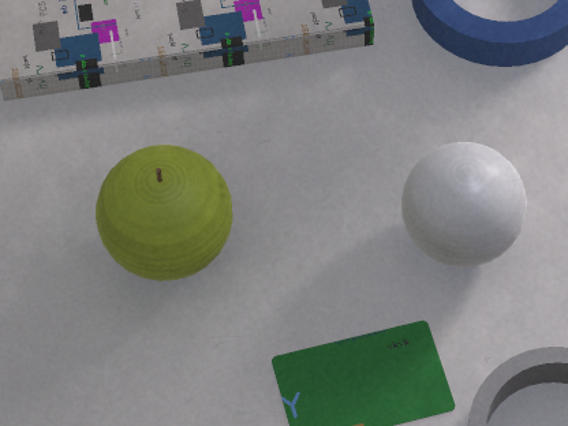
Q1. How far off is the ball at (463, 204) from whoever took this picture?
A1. about 97.8 cm

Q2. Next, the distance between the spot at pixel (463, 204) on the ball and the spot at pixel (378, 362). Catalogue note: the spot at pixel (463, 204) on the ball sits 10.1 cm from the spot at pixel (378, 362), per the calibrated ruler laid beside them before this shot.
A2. 10.1 cm

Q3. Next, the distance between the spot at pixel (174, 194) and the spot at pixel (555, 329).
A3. about 22.5 cm

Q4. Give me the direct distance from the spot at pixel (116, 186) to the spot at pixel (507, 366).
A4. about 23.2 cm

